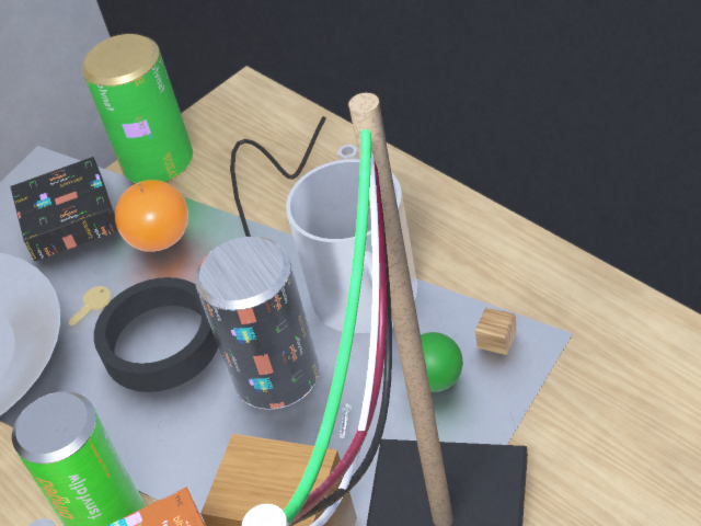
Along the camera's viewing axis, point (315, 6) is 277.4 centimeters out.
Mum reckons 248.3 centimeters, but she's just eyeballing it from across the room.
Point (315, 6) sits 277.4 centimeters from the camera.
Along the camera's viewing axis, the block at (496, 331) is 87.3 centimeters out.
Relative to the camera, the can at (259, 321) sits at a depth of 80.9 centimeters.
